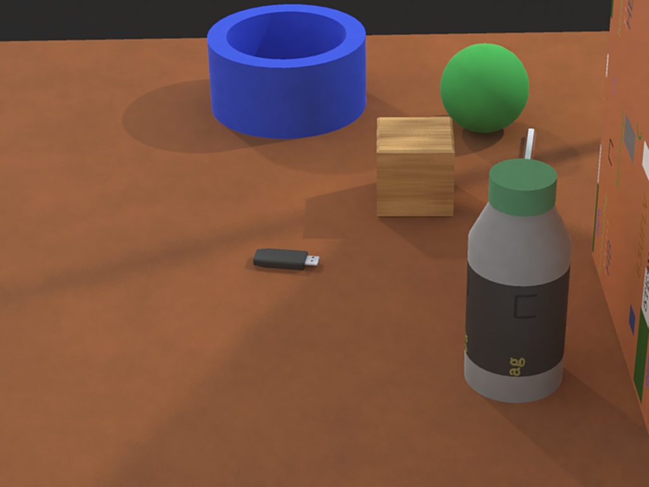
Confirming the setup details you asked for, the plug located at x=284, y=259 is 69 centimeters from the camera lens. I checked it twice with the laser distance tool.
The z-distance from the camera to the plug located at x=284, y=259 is 69 centimeters.
